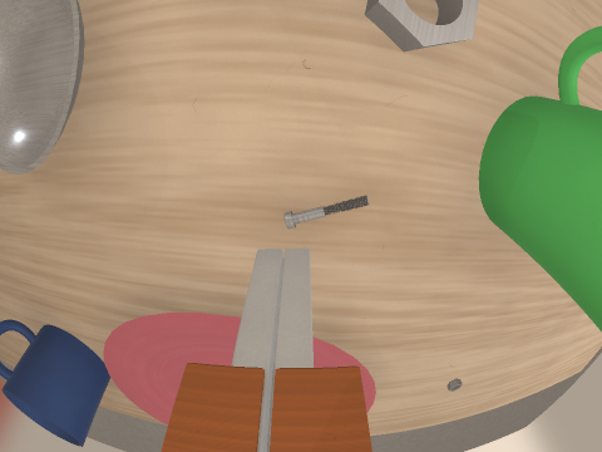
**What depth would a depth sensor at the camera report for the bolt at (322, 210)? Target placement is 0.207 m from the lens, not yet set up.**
0.122 m

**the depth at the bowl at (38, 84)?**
0.086 m

